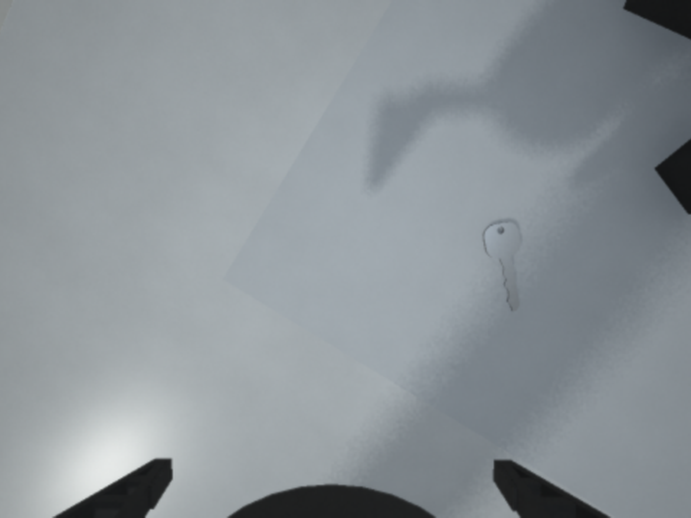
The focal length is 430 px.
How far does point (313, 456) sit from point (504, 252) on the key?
approximately 17 cm
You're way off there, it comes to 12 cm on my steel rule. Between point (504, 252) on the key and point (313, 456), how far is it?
12 cm
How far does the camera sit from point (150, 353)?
approximately 18 cm
